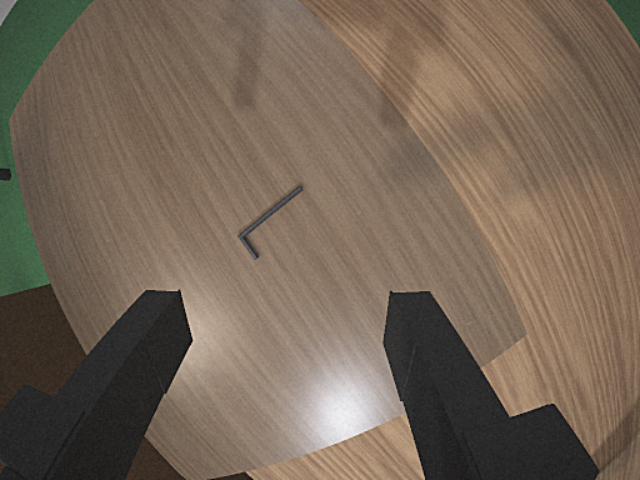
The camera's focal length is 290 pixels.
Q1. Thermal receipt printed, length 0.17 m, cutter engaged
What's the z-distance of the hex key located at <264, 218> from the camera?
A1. The hex key located at <264, 218> sits 0.174 m from the camera.

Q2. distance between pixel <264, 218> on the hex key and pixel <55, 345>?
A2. The distance from pixel <264, 218> on the hex key to pixel <55, 345> is 0.525 m.

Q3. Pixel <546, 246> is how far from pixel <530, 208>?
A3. A straight line from pixel <530, 208> to pixel <546, 246> would be 0.029 m long.

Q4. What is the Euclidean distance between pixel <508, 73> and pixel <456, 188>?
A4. Straight-line distance, pixel <508, 73> to pixel <456, 188>: 0.094 m.

